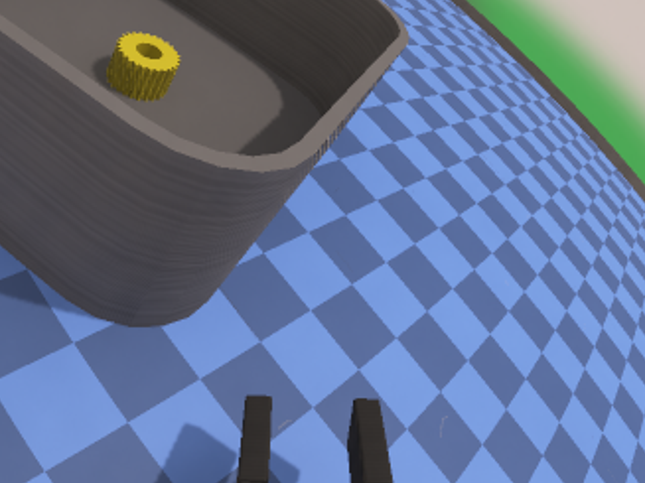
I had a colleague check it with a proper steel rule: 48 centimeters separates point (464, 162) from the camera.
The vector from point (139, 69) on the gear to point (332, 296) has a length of 15.7 centimeters.
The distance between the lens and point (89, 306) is 20.7 centimeters.
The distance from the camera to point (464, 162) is 48 centimeters.
